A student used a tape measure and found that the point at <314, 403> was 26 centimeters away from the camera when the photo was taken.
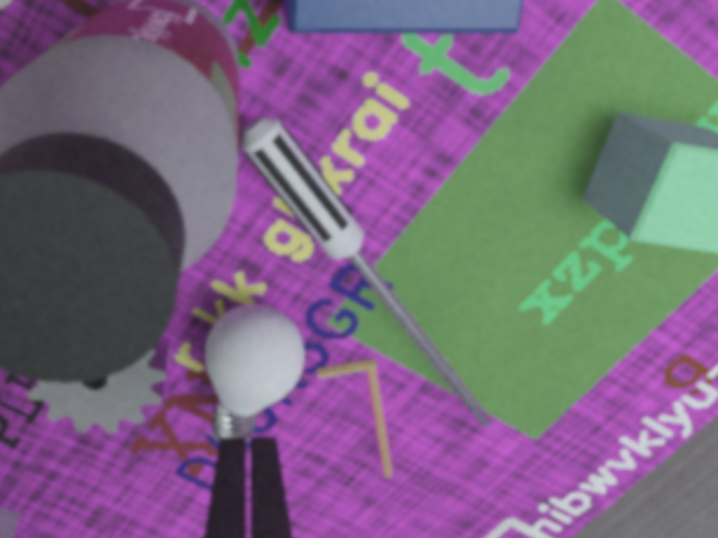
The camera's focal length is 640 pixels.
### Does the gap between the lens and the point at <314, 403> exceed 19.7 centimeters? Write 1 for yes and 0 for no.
1

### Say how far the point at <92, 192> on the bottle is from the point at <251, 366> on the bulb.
13.5 centimeters

